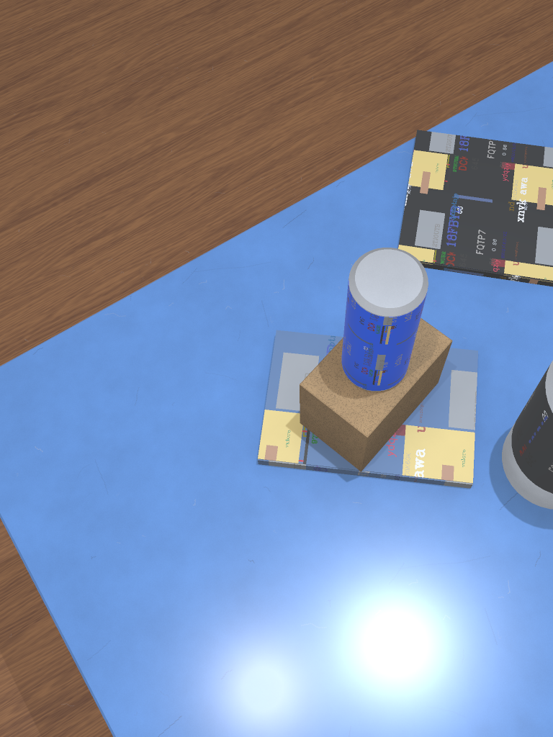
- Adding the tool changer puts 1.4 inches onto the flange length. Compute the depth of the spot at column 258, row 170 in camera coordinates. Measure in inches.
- The spot at column 258, row 170 sits about 77 inches away.
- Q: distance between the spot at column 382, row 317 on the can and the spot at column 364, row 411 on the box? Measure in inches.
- Roughly 5.1 inches in a straight line.
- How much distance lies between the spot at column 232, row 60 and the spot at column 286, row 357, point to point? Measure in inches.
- approx 58 inches
